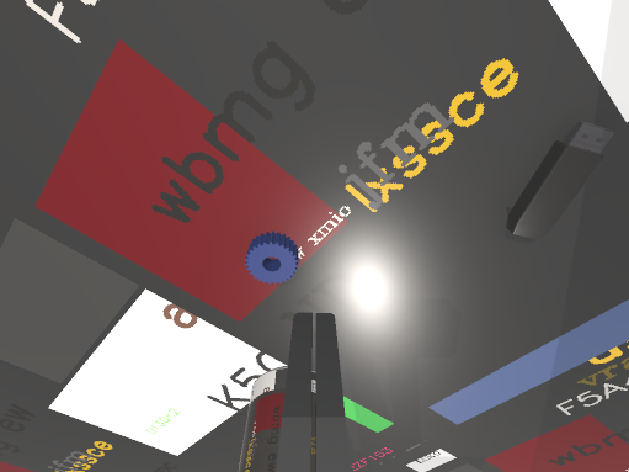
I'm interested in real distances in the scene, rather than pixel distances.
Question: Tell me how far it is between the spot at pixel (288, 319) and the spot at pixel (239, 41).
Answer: That's roughly 13.8cm.

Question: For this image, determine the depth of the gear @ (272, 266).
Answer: Its depth is about 17cm.

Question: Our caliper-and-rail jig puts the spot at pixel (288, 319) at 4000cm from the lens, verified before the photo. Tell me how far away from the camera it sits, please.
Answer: Roughly 19.8cm. The 4000cm figure must have the wrong number or unit.

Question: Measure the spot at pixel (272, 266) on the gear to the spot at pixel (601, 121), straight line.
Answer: I'd say 15cm.

